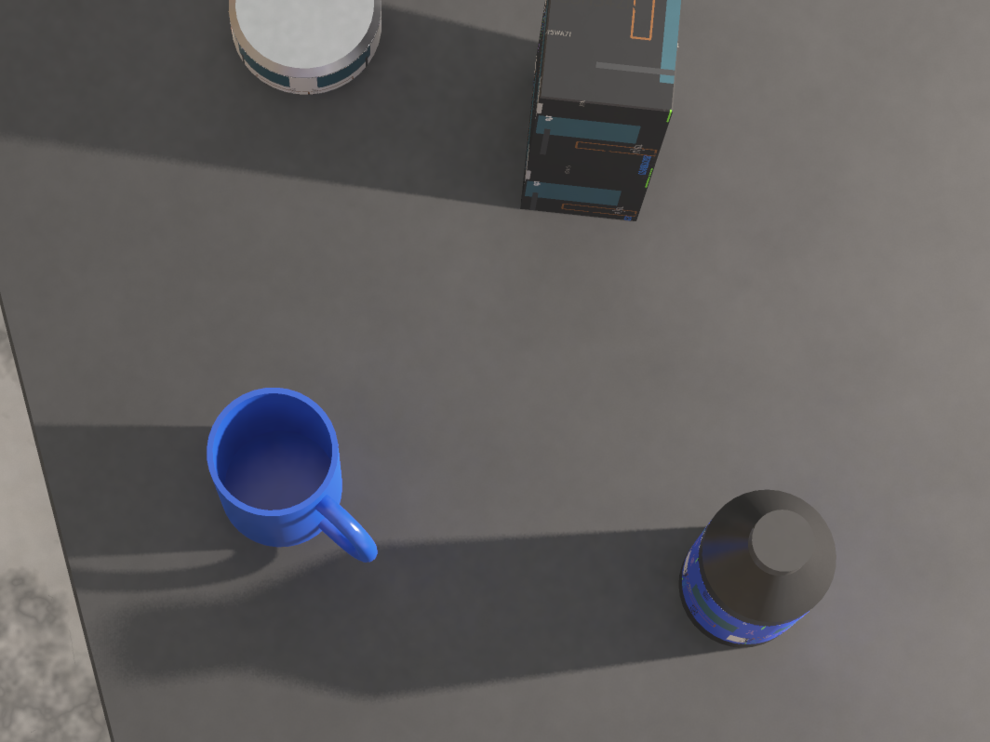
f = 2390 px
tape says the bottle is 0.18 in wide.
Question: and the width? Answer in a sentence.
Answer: 0.18 in can't be right. It looks like about 2.5 in.

